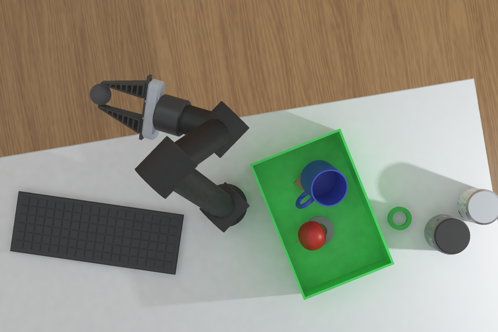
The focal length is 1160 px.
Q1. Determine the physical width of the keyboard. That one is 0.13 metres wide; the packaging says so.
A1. 0.13 metres

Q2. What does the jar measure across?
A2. about 0.08 metres

